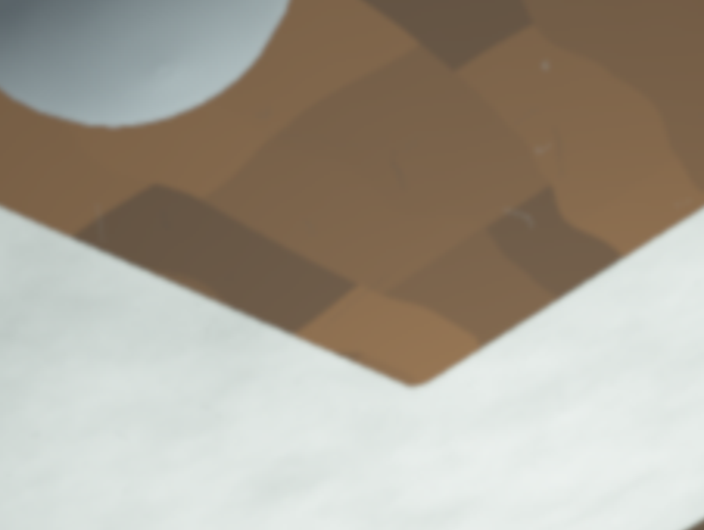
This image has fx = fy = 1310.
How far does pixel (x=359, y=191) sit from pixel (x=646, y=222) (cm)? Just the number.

13.5

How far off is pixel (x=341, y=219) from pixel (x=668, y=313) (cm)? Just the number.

20.7

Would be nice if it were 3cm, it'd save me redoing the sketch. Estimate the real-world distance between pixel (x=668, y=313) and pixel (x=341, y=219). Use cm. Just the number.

20.7

